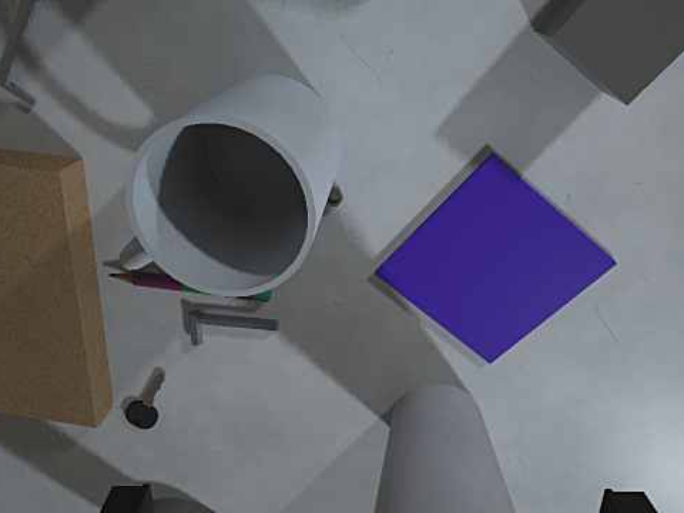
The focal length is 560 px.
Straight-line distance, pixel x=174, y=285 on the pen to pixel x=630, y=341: 27.1 cm.
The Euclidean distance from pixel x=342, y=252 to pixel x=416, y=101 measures 9.4 cm.
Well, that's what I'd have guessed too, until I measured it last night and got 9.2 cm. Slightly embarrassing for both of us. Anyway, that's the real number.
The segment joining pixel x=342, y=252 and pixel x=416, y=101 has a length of 9.2 cm.
